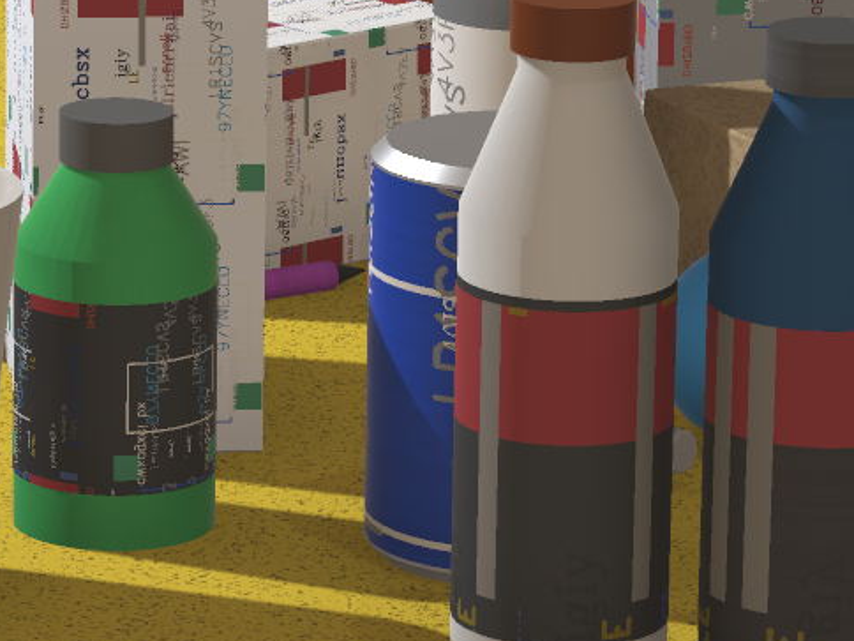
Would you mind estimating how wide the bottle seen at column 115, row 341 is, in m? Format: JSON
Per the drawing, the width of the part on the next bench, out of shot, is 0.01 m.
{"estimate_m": 0.05}
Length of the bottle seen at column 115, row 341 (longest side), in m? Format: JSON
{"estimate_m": 0.12}
